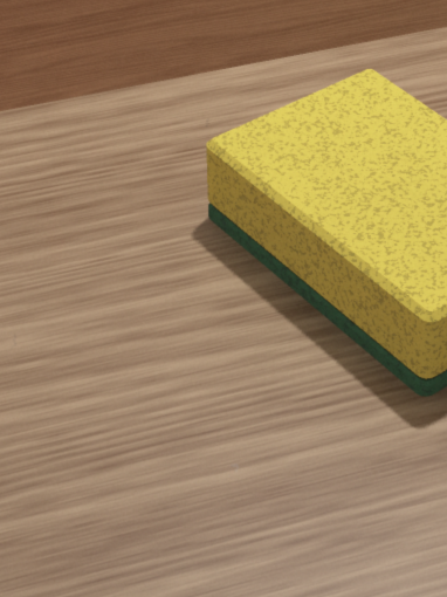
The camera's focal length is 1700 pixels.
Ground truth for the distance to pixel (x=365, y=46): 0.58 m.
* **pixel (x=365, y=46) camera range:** 0.58 m.
